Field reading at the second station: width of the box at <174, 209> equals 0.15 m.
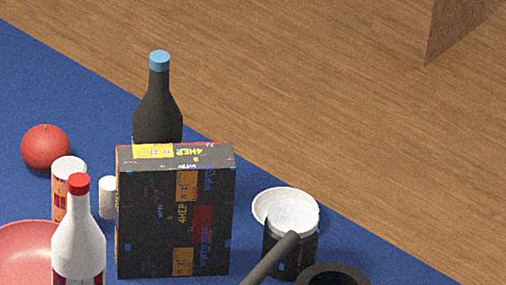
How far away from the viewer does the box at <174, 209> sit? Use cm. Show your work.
Real size ~ 15.0 cm (from the question)
Edge pixels: (116, 210), (232, 210)
Apparent size = 232 - 116 = 116 px
Focal length ~ 1890 px
Depth = focal length * real size / apparent size = 1890 * 15.0 / 116 = 244.4 cm
